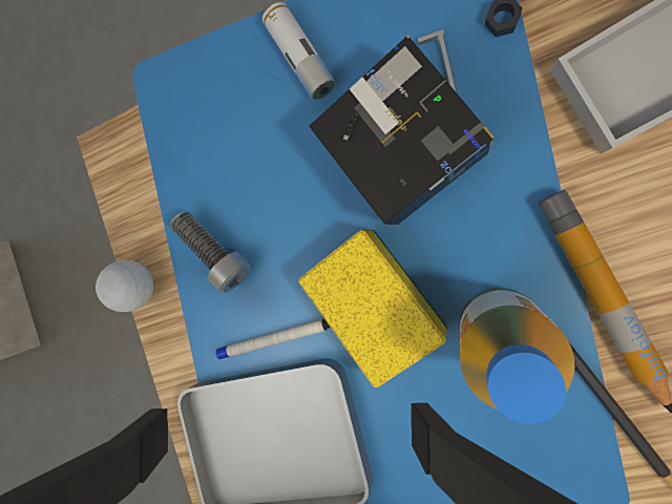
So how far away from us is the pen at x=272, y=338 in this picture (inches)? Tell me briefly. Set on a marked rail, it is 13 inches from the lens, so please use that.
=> According to the information above, 13 inches.
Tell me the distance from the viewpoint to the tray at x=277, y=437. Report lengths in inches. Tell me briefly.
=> Depth: 13.4 inches.
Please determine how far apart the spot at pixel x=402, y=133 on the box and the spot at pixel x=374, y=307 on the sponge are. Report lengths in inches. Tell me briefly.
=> It comes to 4.3 inches.
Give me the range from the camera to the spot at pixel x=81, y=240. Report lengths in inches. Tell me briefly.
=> Depth: 62.6 inches.
